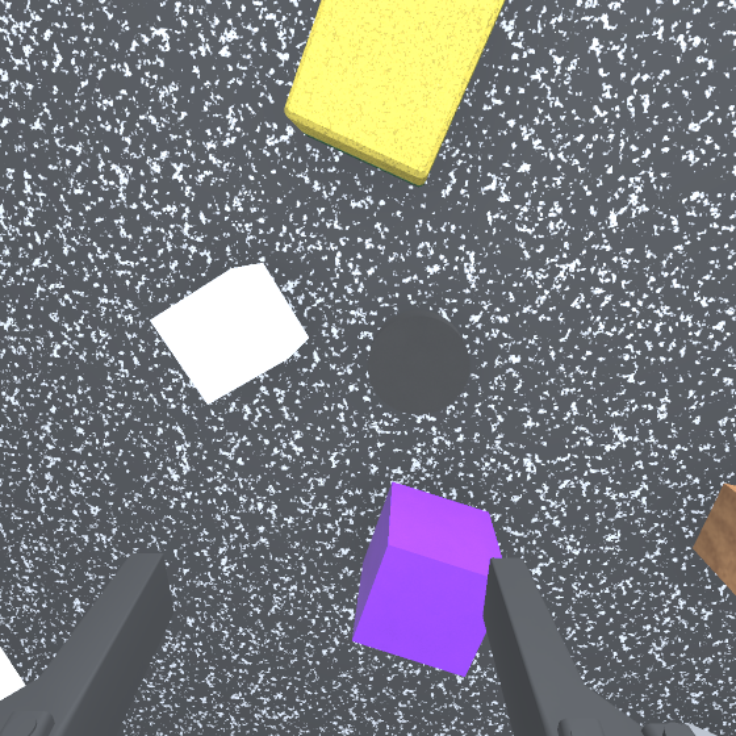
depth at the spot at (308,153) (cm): 20.2
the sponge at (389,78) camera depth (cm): 16.2
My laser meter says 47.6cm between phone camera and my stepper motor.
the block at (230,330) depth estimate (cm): 18.4
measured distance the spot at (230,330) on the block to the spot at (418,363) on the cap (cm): 7.9
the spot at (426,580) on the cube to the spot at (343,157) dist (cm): 18
